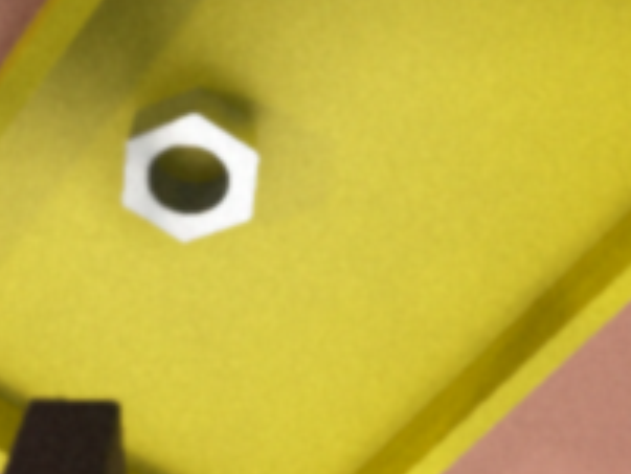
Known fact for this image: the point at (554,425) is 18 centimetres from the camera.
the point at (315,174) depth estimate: 15.4 centimetres
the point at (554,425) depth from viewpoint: 18 centimetres
